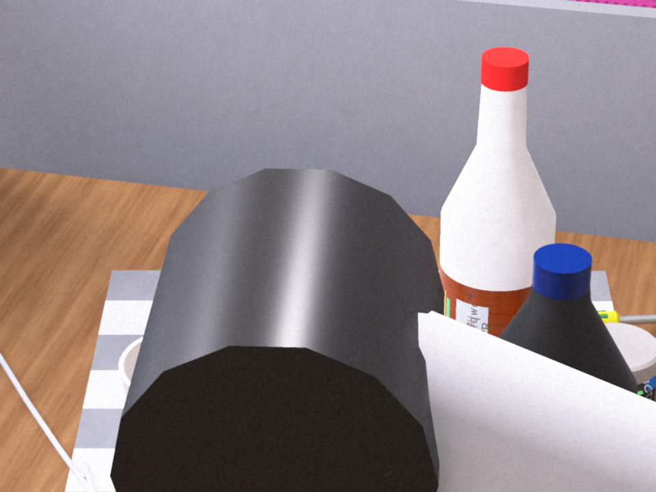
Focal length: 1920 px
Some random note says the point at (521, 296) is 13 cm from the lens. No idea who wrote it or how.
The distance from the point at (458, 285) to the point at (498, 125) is 11.5 cm.
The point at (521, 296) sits 126.4 cm from the camera.
